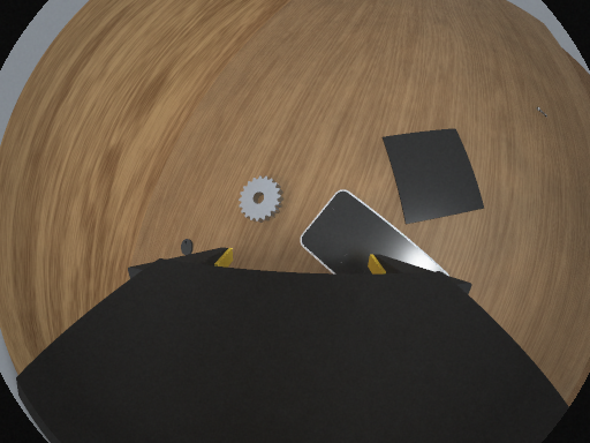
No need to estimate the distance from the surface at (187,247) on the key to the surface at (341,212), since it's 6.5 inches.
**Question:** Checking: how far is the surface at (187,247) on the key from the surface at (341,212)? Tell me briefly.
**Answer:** Based on your figure, 6.5 inches.

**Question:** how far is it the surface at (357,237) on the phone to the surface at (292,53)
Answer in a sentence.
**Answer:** I get 10 inches.

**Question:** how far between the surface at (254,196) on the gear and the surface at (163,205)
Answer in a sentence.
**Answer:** I get 5.8 inches.

